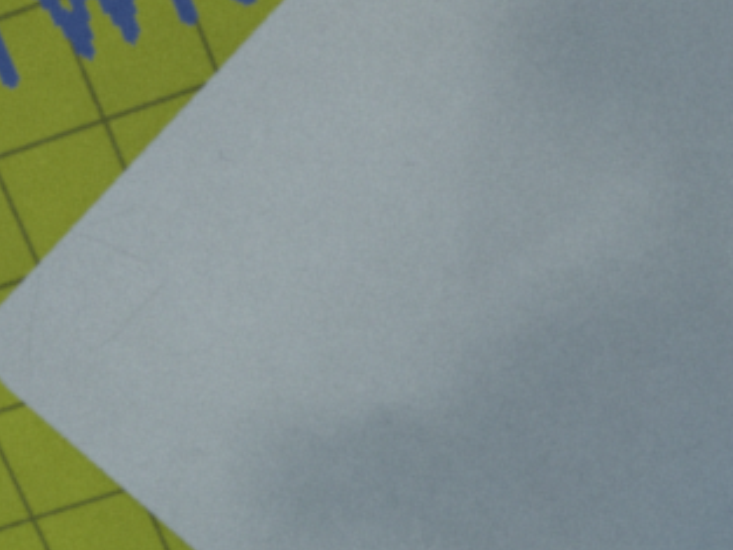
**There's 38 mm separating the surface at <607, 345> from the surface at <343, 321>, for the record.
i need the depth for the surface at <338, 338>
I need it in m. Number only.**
0.179

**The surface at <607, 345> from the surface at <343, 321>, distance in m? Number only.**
0.038

